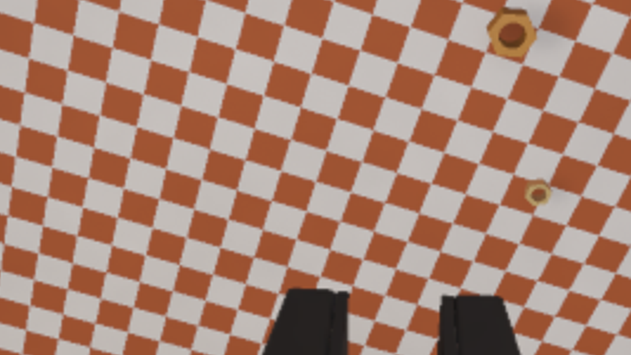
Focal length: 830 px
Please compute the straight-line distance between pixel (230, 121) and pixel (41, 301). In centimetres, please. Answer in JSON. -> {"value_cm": 13.3}
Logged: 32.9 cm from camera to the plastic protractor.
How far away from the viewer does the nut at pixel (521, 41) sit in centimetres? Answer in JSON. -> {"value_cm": 30.7}
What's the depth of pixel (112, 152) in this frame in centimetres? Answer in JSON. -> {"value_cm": 35.4}
